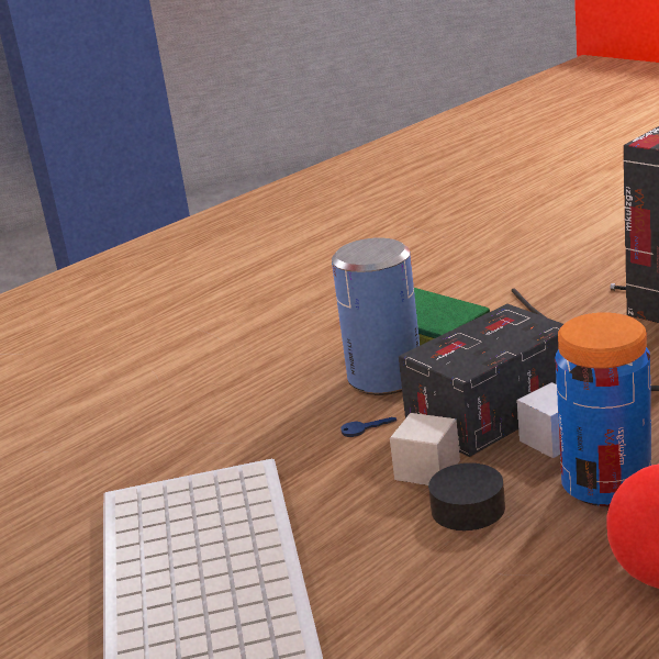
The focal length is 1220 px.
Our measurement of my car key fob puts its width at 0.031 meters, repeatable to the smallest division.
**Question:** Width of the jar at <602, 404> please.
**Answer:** 0.063 meters

